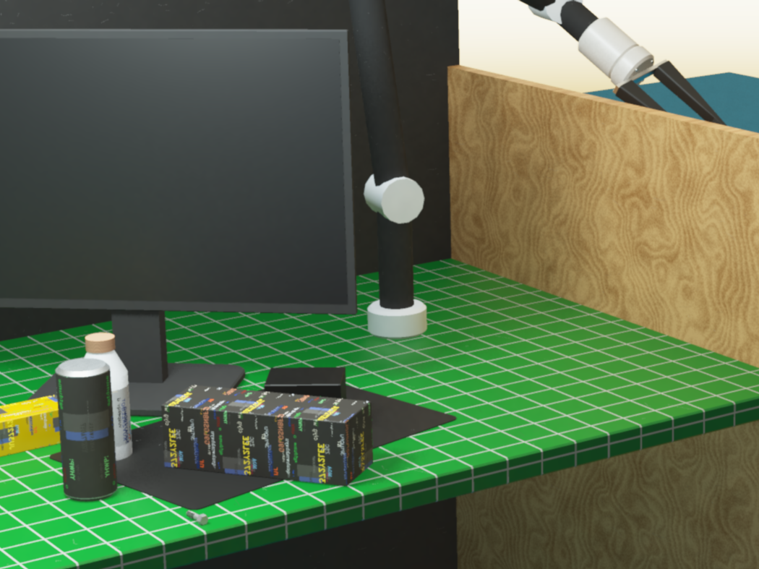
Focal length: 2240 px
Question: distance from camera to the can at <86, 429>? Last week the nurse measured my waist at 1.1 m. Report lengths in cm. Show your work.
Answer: Real size ≈ 5.2 cm
Edge pixels: (59, 431), (114, 428)
Size in the image = √((114 - 59)² + (431 - 428)²) = 55 px
Depth = focal length · real size / size in the image = 2240 · 5.2 / 55 = 211.8 cm
